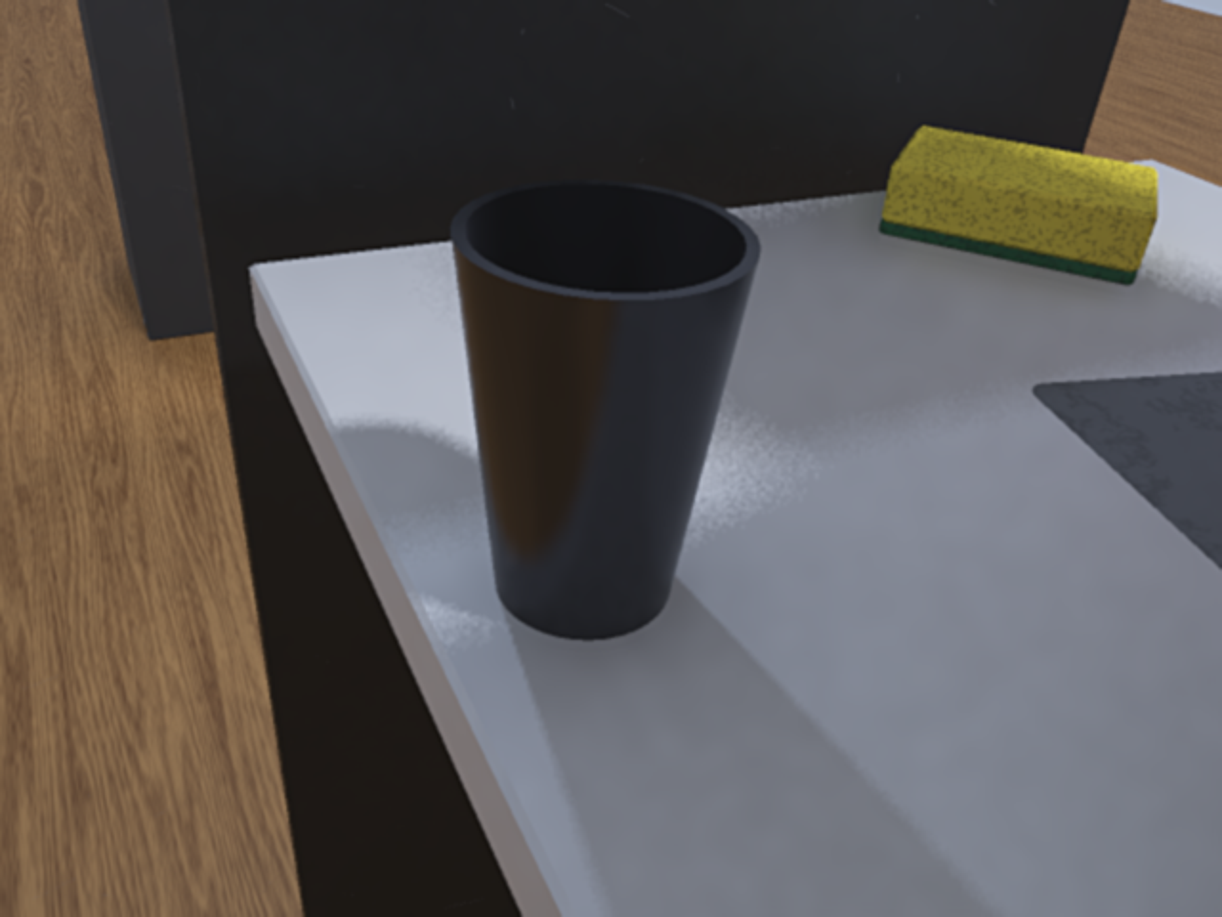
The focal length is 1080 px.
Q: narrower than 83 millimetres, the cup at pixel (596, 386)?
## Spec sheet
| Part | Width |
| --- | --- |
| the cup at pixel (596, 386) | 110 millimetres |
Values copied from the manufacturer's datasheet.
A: no
